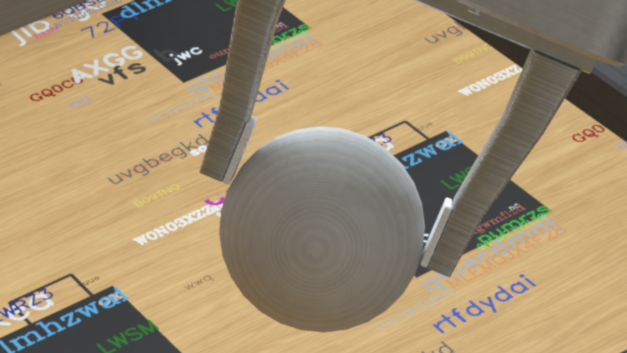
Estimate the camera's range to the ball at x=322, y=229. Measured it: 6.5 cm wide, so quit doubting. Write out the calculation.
Real size = 6.5 cm (as stated)
Opposite edges: (234, 177), (409, 282)
Size in pixels = sqrt((409 - 234)**2 + (282 - 177)**2) = 204 px
Focal length ~ 2340 px
Depth = focal length * real size / size in pixels = 2340 * 6.5 / 204 = 74.6 cm
